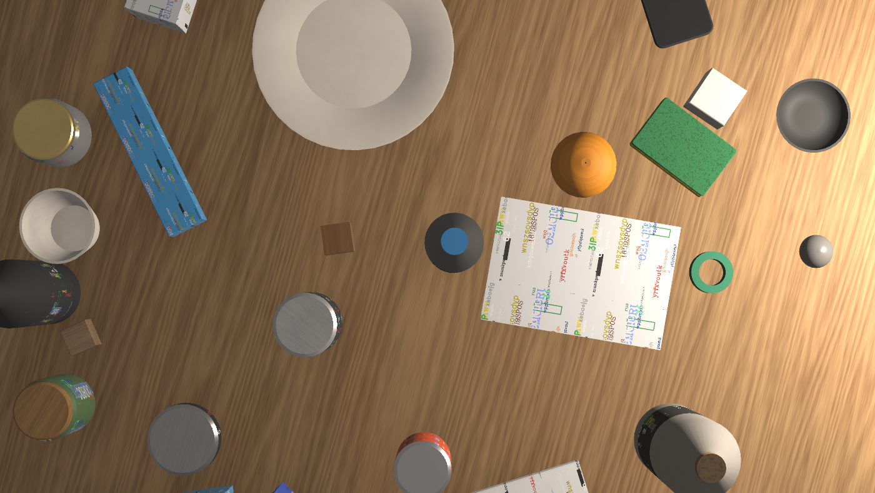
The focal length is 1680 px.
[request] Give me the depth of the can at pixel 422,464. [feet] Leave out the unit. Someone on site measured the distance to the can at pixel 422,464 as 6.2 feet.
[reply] 6.2
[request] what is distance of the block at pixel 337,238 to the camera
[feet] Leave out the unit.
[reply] 6.5
